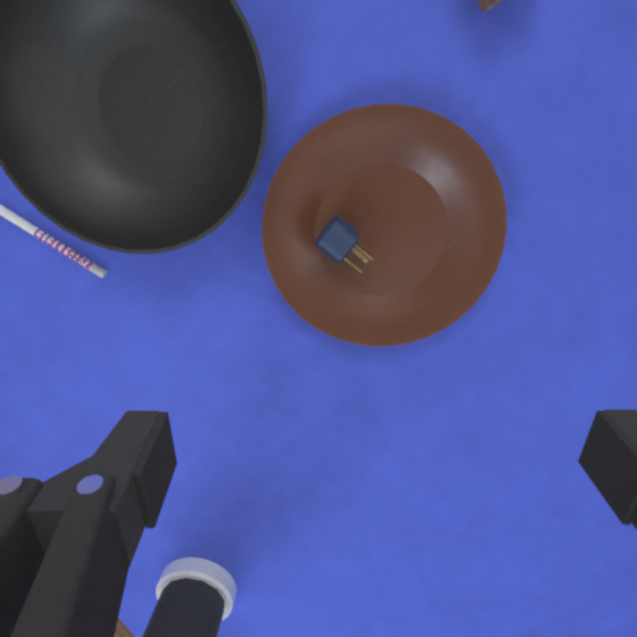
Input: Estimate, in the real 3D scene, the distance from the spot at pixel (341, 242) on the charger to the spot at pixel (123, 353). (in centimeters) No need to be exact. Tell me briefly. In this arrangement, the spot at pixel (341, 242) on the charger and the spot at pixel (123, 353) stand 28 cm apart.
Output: Using the given value, 28 cm.
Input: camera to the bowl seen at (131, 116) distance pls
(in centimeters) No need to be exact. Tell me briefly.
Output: 40 cm.
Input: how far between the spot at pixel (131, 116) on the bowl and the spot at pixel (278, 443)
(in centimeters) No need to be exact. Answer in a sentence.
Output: It comes to 37 cm.
